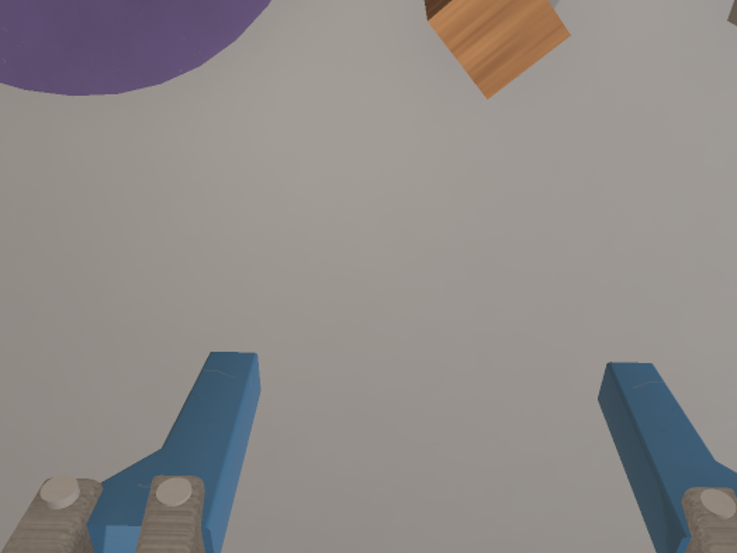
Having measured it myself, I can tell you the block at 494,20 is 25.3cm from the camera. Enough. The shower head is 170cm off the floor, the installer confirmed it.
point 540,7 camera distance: 25cm.
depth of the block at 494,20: 25.3cm.
